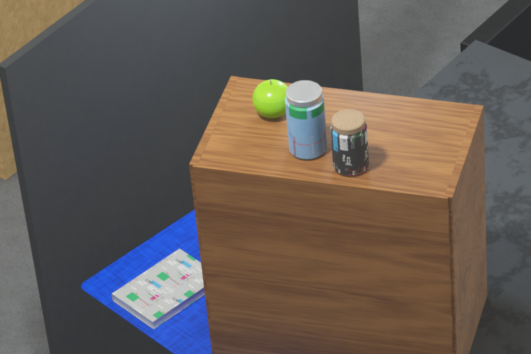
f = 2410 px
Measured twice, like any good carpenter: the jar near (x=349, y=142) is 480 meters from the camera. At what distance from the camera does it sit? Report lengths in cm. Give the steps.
480 meters can't be right, so I'll go by the picture.
True size ≈ 6.7 cm
Endpoints: (331, 143), (367, 141)
Size in the image = √((367 − 331)² + (143 − 141)²) = 36 px
Distance from the camera = focal length × true size ÷ size in the image = 2410 × 6.7 ÷ 36 = 448.5 cm
